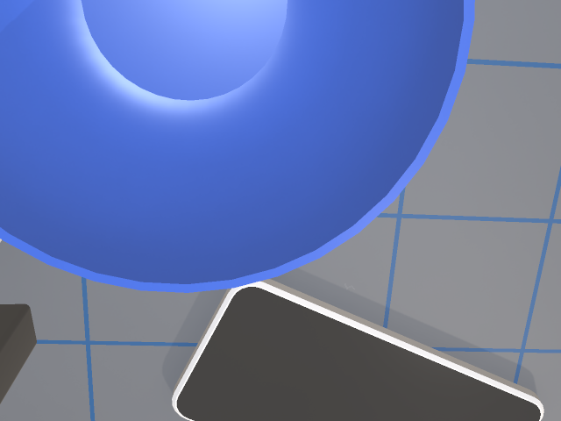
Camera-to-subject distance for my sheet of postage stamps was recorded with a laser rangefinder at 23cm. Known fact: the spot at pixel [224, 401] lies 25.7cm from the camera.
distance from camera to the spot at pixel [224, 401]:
25.7cm
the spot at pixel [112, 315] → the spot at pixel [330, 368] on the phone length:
7.9cm
